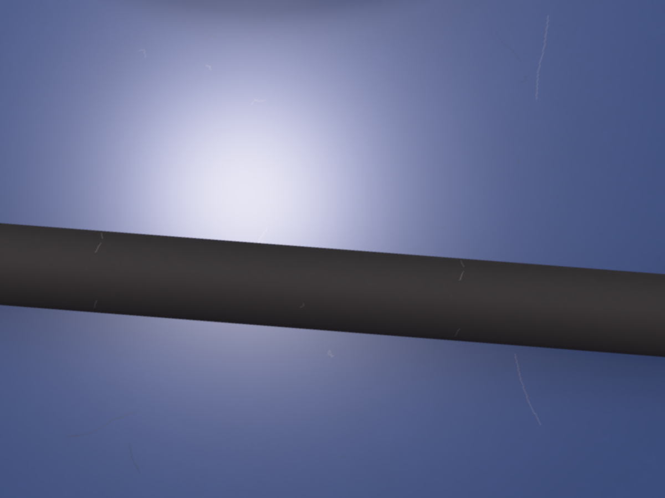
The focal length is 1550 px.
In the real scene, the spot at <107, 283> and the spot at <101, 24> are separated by 8.8 cm, point to point.
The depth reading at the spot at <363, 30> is 49.1 cm.
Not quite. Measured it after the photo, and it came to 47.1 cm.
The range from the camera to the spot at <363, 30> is 47.1 cm.
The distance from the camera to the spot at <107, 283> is 44.1 cm.
